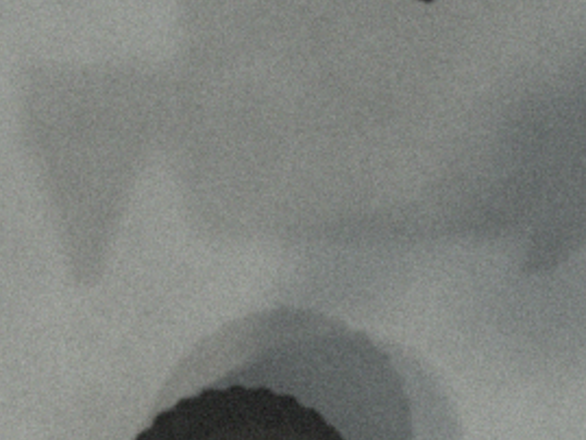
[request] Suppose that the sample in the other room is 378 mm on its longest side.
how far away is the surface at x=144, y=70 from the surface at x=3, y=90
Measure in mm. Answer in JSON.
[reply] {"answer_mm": 28}
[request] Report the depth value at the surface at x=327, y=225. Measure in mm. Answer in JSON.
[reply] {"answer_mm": 197}
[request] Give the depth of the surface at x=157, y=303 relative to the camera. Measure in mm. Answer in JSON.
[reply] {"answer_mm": 192}
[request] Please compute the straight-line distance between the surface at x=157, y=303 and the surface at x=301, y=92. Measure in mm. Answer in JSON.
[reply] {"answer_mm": 52}
